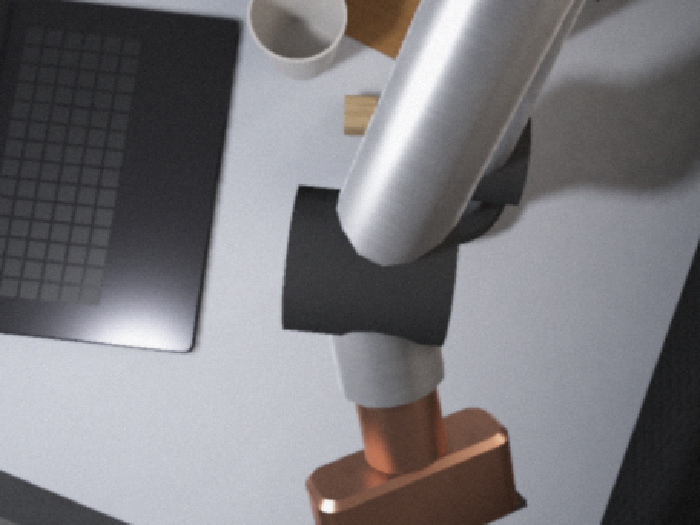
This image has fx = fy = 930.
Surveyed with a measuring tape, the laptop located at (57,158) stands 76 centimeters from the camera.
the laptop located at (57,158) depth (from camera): 76 centimeters
